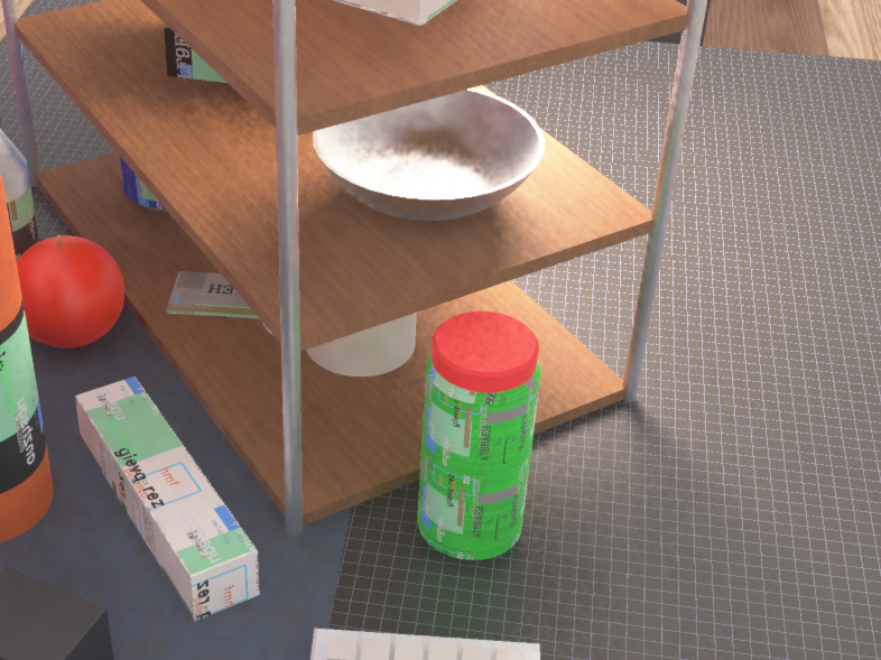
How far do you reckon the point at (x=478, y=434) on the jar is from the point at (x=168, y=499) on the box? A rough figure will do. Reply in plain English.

Straight line: 20 cm.

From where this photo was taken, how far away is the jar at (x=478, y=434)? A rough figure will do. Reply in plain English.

Approximately 81 cm.

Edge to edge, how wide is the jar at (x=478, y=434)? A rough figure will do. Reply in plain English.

The jar at (x=478, y=434): about 6 cm.

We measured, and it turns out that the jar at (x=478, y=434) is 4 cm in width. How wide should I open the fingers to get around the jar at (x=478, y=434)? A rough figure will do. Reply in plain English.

4 cm

